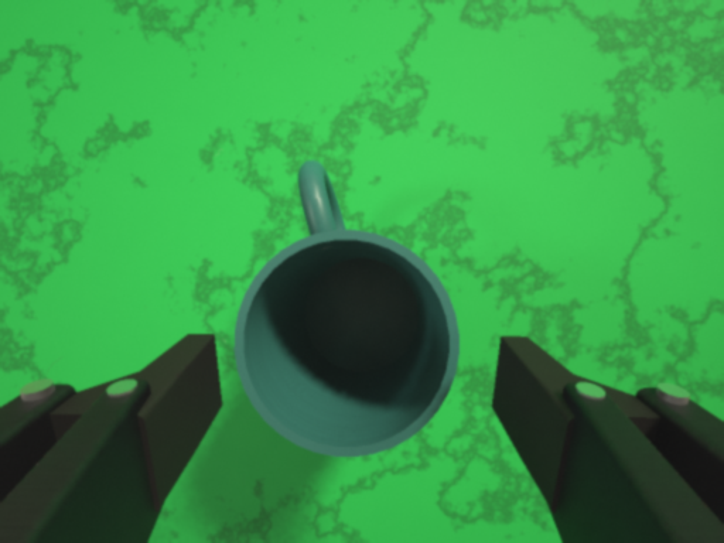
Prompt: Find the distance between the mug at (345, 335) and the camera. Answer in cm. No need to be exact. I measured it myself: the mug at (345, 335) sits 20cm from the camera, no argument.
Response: 20cm.

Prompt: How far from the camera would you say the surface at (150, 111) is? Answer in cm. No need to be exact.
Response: Approx. 21cm.

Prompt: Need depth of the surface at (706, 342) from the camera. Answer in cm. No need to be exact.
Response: Approx. 19cm.

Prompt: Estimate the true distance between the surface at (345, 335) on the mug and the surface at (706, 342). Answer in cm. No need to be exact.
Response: Approx. 20cm.

